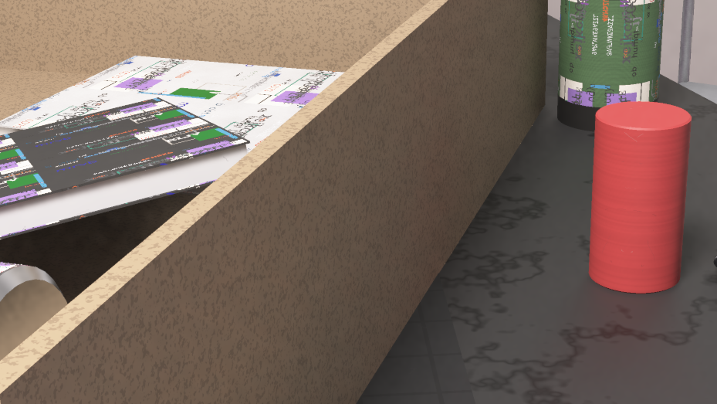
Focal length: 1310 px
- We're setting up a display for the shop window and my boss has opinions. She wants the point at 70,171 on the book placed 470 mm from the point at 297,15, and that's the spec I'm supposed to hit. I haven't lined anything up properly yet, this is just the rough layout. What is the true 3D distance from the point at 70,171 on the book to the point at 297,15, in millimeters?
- My estimate is 330 mm.
